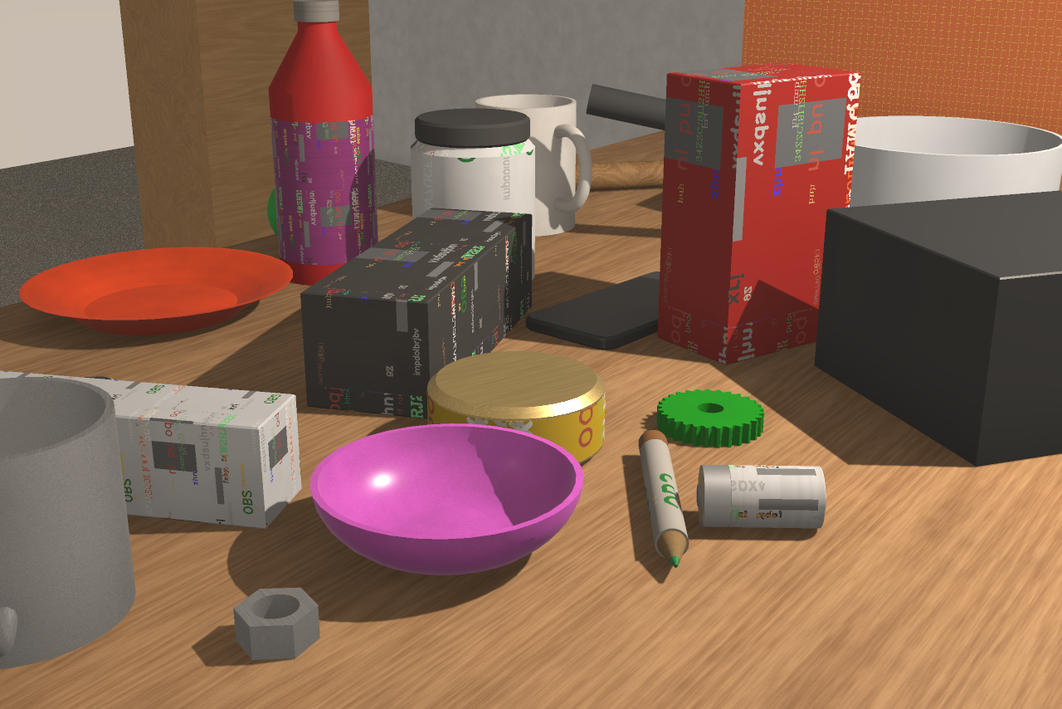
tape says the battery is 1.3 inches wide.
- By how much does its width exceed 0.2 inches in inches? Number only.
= 1.1
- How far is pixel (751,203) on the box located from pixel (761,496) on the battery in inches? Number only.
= 11.9
